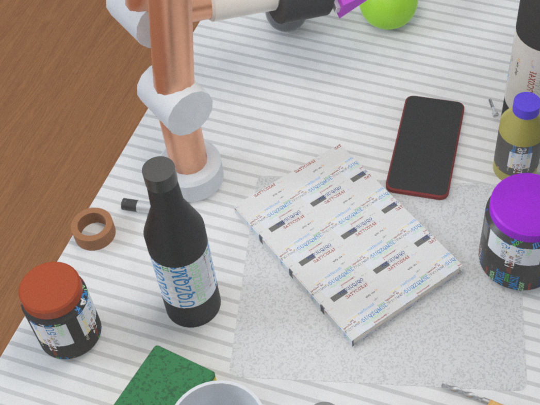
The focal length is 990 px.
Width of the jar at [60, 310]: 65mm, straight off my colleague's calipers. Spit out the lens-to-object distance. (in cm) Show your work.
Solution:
Physical size ≈ 6.5 cm (from the question)
Edges: (30, 325), (90, 295)
Size in the image = √((90 - 30)² + (325 - 295)²) = 67 px
Distance = focal length × physical size / size in the image = 990 × 6.5 / 67 = 96.0 cm
